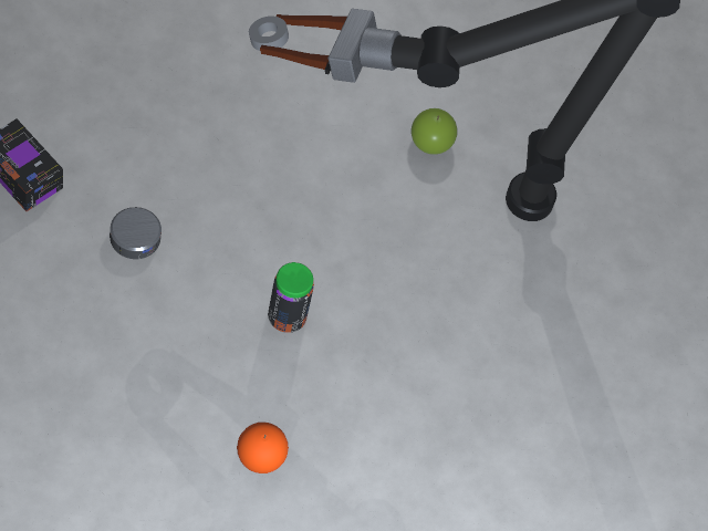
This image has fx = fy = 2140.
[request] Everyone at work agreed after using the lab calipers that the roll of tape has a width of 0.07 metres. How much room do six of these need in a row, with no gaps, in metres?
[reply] 0.42 metres.
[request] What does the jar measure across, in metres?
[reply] About 0.08 metres.
